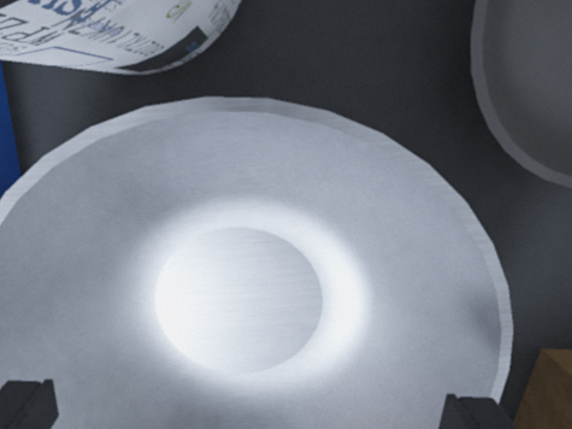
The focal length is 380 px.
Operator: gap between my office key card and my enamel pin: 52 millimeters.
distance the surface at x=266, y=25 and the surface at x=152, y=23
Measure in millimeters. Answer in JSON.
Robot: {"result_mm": 67}
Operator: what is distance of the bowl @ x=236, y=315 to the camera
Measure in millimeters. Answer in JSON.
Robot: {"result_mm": 148}
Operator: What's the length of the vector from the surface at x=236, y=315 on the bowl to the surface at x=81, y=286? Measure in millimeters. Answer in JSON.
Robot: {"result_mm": 58}
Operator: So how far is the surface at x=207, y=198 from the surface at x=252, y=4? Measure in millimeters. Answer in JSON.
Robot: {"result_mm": 62}
